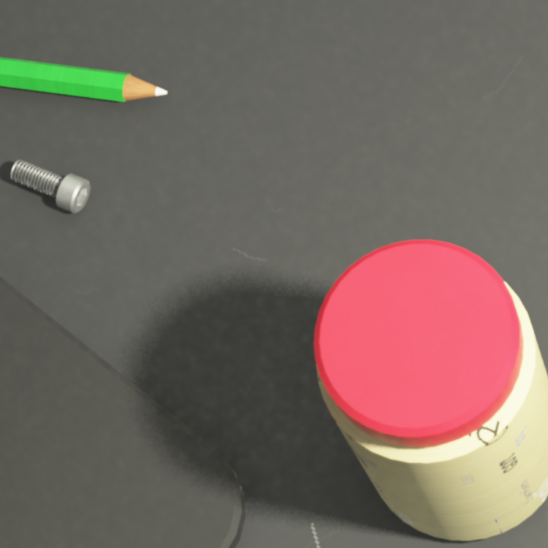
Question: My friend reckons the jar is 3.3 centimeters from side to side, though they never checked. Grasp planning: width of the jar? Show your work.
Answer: Depth ≈ 74.0 cm
Opposite edges: (338, 424), (541, 357)
Span in pixels = sqrt((541 - 338)^2 + (424 - 357)^2) = 214 px
Focal length ≈ 2570 px
Real span = depth * span in pixels / focal length = 74.0 * 214 / 2570 = 6.2 cm
